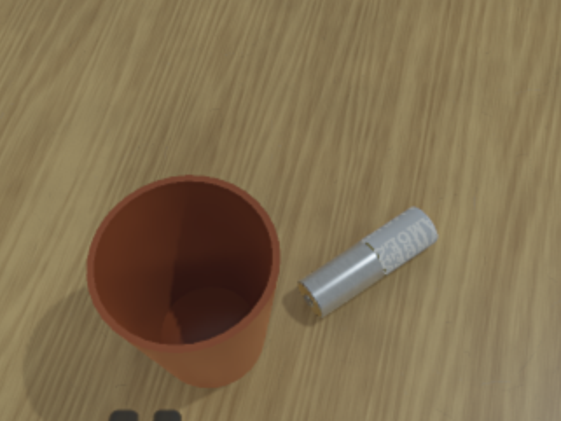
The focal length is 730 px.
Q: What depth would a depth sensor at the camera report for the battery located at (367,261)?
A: 0.353 metres
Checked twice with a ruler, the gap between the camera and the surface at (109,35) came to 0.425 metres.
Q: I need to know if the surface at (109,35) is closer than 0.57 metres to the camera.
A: yes
